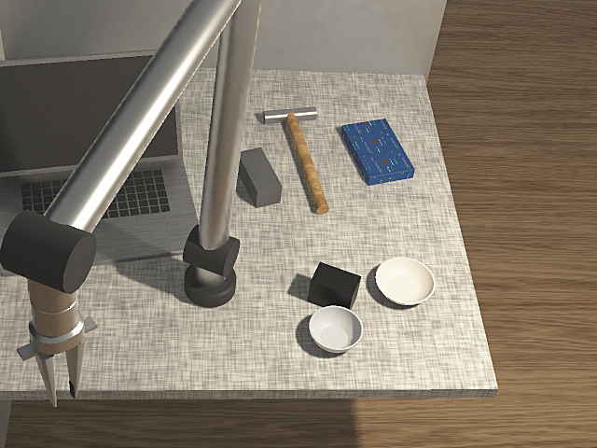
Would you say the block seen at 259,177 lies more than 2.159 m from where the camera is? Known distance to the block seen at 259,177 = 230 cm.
Yes.
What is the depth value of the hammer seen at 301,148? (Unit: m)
Approx. 2.418 m.
